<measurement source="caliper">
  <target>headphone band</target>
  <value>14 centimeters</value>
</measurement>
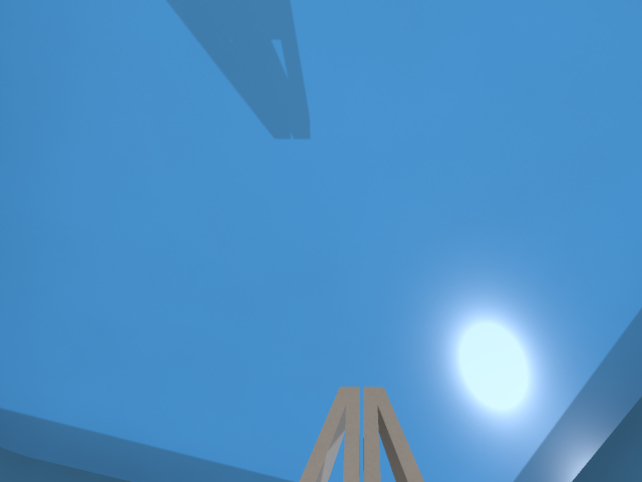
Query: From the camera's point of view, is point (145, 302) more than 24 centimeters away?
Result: no
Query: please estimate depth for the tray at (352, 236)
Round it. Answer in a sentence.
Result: In camera coordinates, the tray at (352, 236) has a depth of 15 centimeters.
